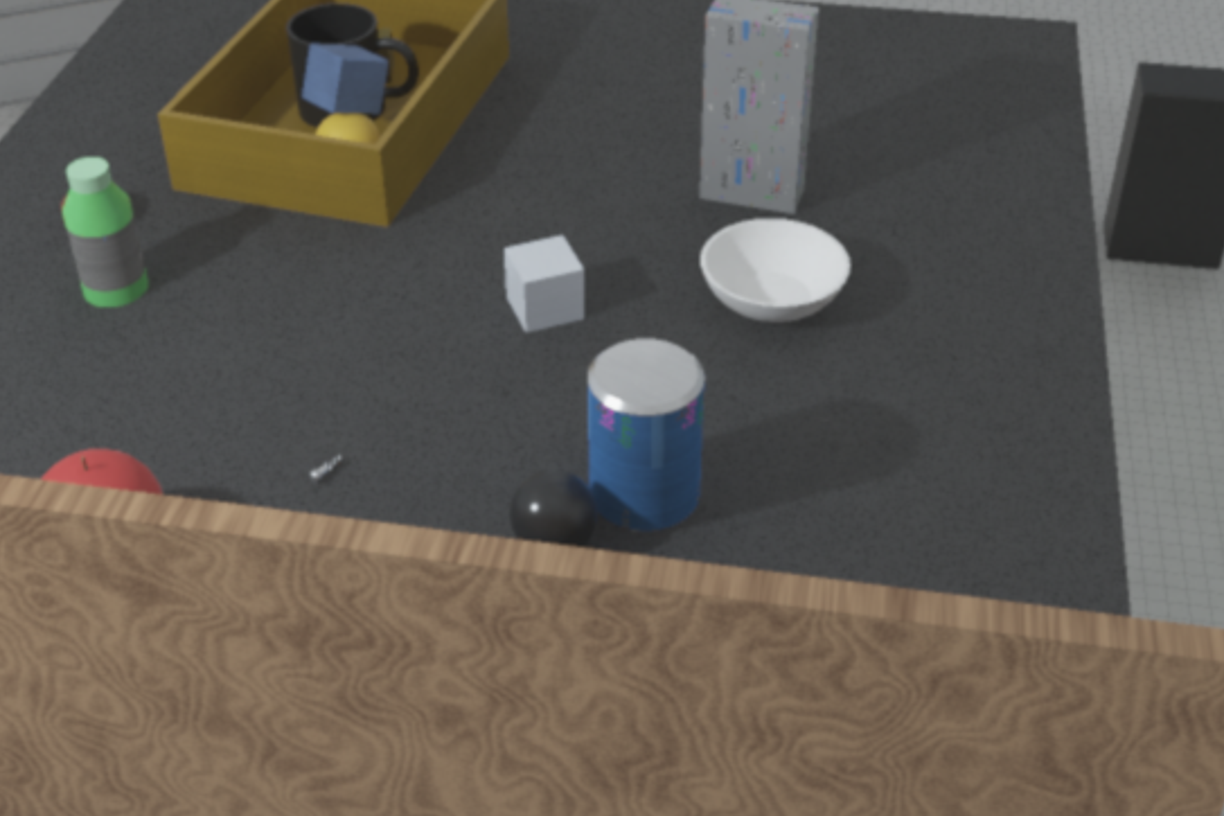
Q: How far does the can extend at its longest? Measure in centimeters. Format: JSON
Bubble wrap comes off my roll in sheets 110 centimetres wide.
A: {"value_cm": 12.6}
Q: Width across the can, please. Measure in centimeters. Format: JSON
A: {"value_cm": 7}
